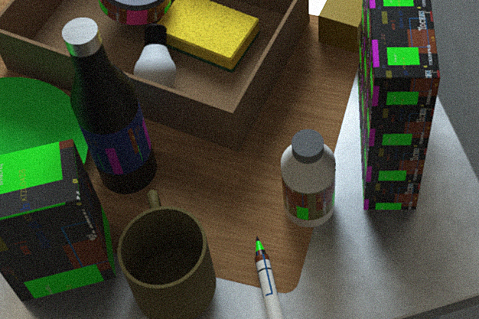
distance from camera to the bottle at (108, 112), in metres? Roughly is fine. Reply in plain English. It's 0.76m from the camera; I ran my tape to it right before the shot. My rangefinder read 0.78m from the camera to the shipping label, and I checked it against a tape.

The camera is 0.76m from the bottle at (108, 112).

